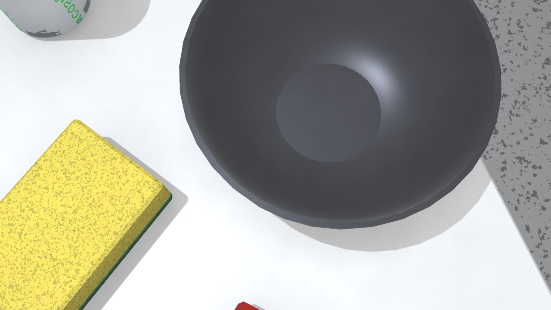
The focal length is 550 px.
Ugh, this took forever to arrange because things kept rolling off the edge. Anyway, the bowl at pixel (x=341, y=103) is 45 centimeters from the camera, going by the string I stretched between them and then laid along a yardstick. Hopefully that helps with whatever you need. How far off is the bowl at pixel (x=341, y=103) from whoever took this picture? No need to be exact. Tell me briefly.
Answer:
That's 45 centimeters.
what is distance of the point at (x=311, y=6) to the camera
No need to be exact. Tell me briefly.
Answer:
45 centimeters.
